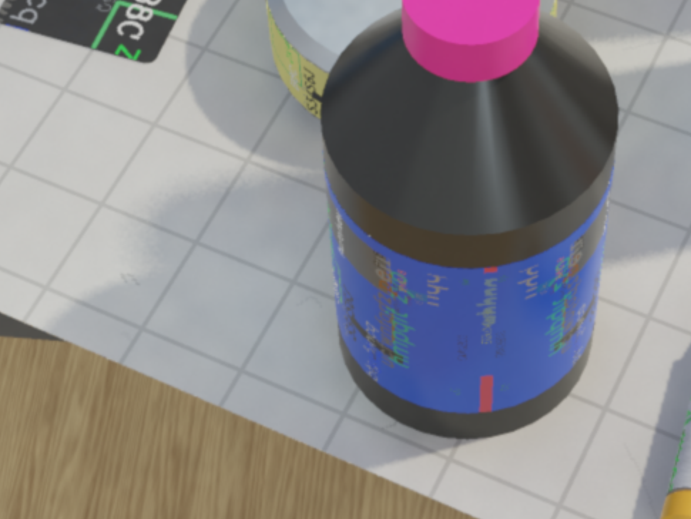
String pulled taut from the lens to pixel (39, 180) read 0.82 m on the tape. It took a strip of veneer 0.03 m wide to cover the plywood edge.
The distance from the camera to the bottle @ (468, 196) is 0.63 m.
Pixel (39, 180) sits 0.82 m from the camera.
